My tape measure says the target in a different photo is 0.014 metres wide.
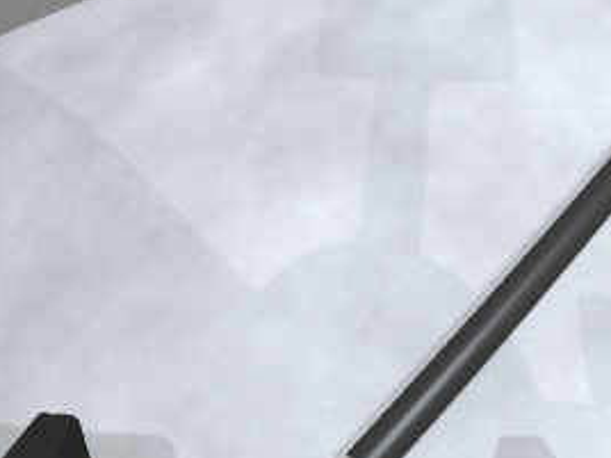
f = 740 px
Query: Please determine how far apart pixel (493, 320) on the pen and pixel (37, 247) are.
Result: 0.173 metres
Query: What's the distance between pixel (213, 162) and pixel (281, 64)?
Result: 0.052 metres
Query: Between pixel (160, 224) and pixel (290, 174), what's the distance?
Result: 0.047 metres
